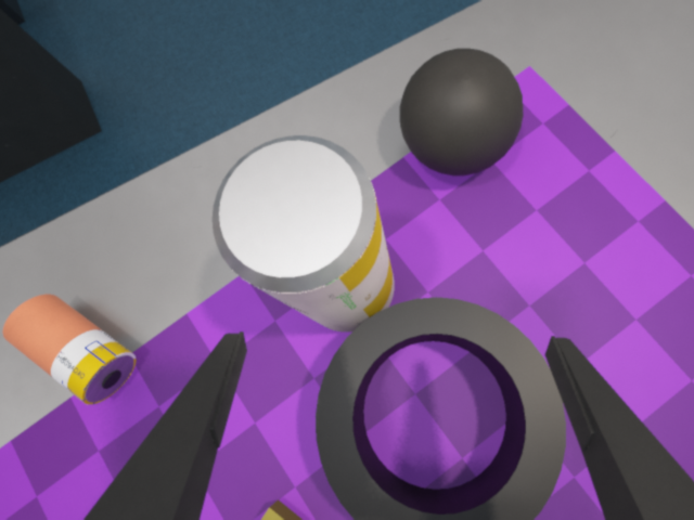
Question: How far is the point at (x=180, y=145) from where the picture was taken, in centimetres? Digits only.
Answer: 139.7

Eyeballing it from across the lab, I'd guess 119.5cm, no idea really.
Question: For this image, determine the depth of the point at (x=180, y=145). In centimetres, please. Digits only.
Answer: 139.7

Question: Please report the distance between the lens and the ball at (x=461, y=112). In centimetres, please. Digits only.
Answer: 22.6

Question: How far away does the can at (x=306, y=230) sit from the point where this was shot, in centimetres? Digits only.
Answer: 14.6

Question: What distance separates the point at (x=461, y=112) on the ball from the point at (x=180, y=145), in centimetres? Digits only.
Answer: 131.1

